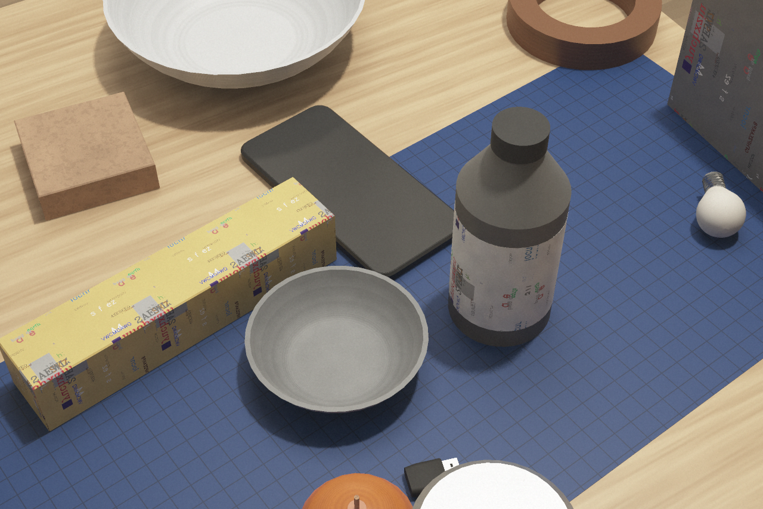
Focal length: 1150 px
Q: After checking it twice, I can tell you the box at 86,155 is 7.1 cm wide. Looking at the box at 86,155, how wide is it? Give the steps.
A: True size = 7.1 cm (from the question)
No estimate is needed, so the answer is 7.1 cm.
